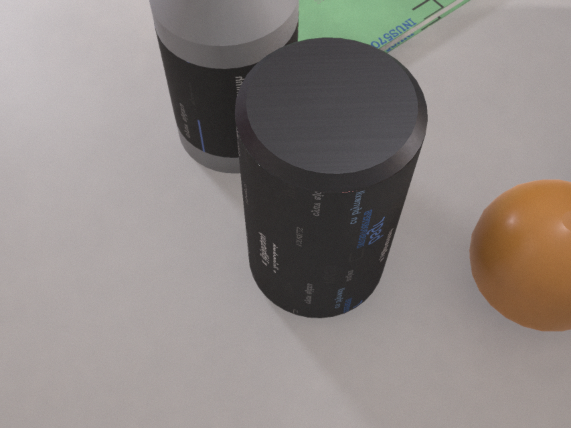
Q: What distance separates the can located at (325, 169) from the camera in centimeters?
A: 21.9
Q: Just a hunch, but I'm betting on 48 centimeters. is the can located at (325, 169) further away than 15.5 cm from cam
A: yes
